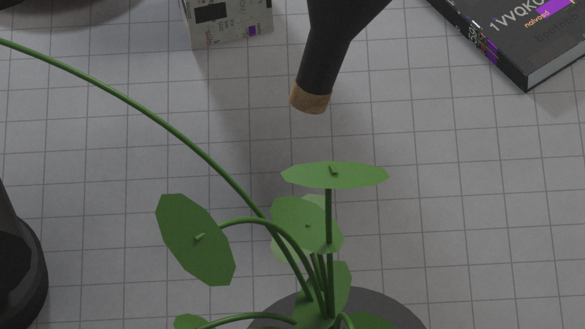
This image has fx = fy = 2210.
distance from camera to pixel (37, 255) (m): 1.71
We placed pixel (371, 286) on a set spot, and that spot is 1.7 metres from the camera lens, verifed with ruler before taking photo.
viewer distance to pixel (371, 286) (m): 1.7
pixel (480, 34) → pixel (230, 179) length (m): 0.51
